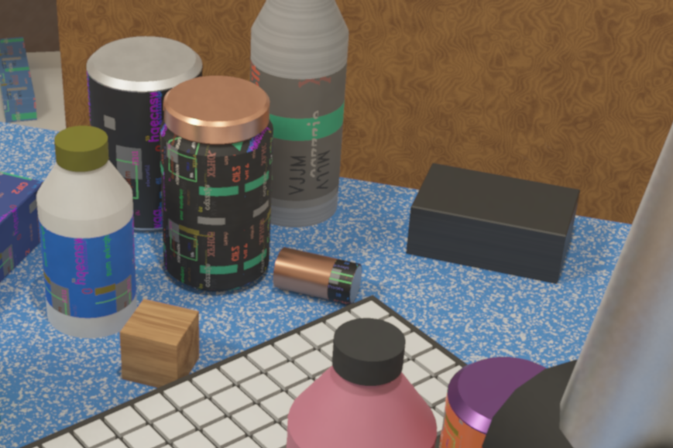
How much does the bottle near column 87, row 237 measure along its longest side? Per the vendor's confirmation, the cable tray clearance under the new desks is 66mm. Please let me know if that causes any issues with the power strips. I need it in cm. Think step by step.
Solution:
Depth ~ 78.2 cm
Endpoints: (80, 126), (91, 337)
Span in pixels = sqrt((91 - 80)**2 + (337 - 126)**2) = 211 px
Focal length ~ 1350 px
Actual span = depth * span in pixels / focal length = 78.2 * 211 / 1350 = 12.2 cm
